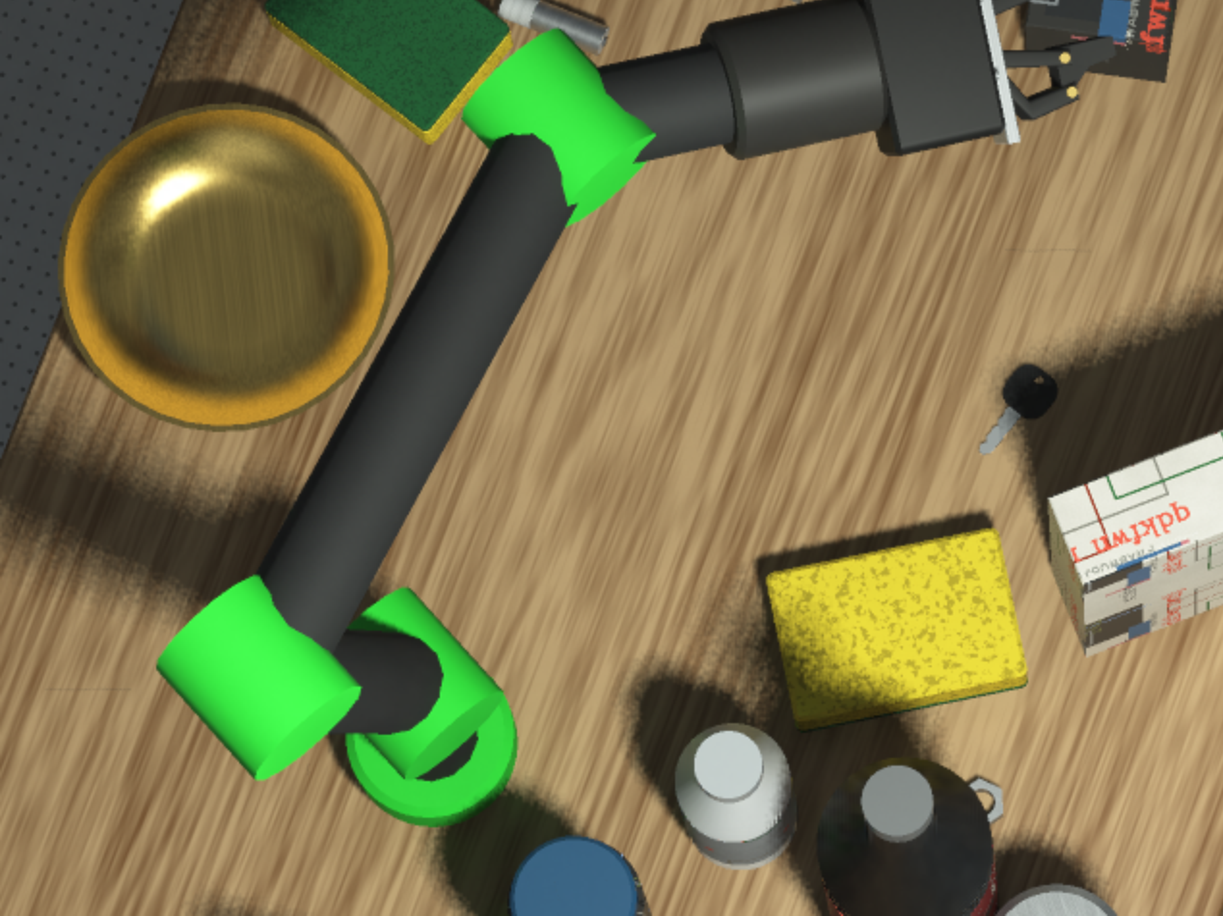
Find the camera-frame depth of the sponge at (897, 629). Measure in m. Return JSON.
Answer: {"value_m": 4.21}
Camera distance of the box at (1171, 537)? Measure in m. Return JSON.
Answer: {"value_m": 4.08}
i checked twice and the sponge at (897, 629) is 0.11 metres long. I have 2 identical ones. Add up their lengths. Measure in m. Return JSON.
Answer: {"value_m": 0.22}
